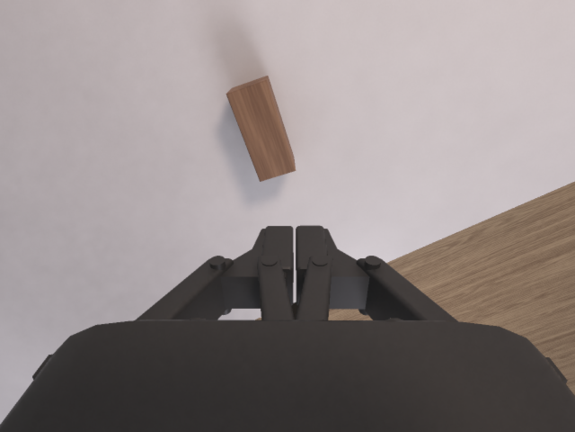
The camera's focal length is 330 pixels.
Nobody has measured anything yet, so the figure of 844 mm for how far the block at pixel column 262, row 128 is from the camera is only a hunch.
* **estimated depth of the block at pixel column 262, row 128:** 202 mm.
